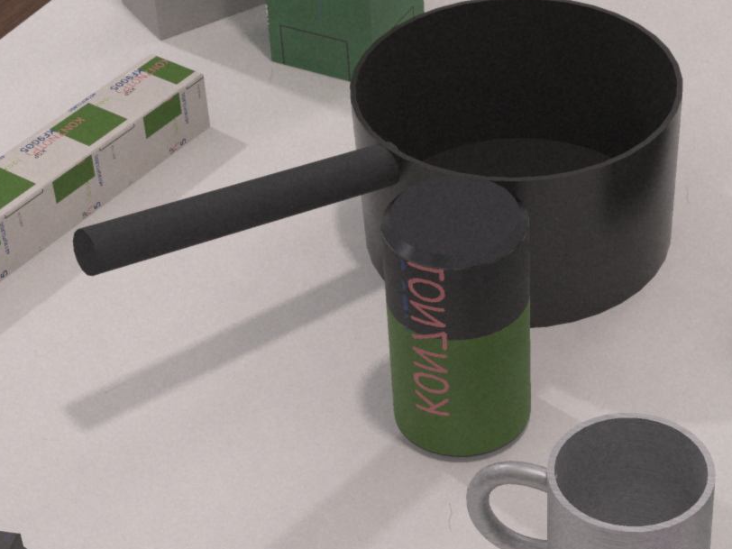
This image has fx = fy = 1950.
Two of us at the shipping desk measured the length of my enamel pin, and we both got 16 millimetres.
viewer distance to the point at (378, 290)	1020 millimetres.
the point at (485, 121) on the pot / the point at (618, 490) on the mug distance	313 millimetres.
